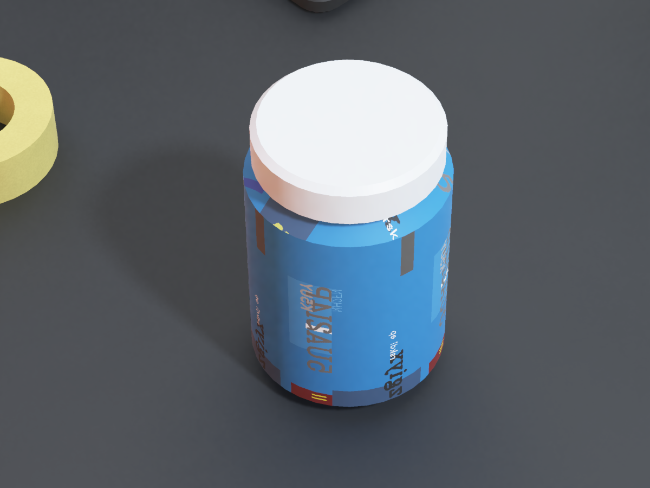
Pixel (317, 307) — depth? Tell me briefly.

Around 590 mm.

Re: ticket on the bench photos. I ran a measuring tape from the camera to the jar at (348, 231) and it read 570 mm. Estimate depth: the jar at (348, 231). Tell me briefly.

I'll go with the given 570 mm.

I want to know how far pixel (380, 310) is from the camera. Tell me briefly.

592 mm.

